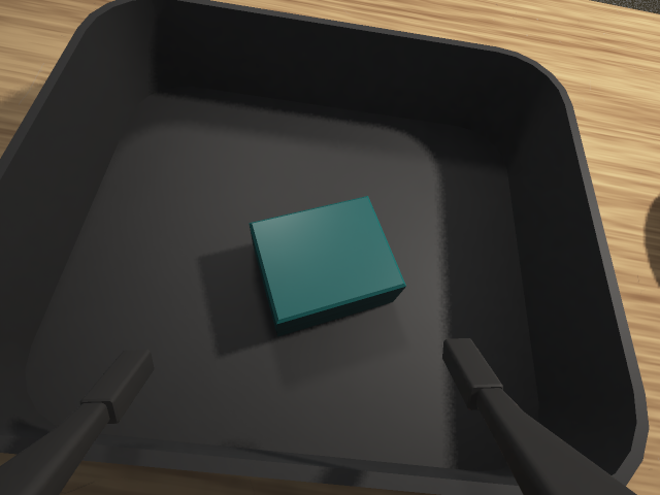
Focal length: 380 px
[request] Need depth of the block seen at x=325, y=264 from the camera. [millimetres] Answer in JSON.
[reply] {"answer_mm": 188}
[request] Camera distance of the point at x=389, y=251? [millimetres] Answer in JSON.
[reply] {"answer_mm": 195}
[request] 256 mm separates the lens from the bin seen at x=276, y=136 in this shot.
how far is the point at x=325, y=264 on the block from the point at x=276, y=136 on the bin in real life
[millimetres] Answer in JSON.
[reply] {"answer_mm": 112}
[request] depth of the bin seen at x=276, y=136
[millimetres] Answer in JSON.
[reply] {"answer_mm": 256}
